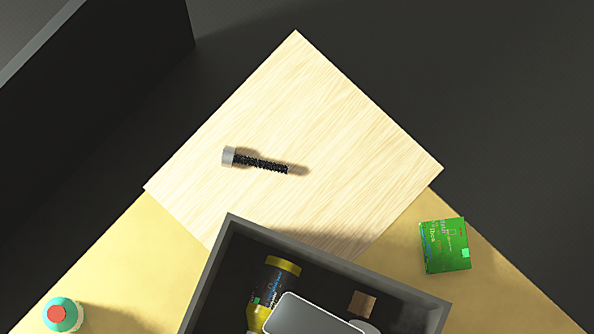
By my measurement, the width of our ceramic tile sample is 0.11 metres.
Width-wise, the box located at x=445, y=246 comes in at 0.08 metres.
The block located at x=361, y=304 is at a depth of 2.42 metres.
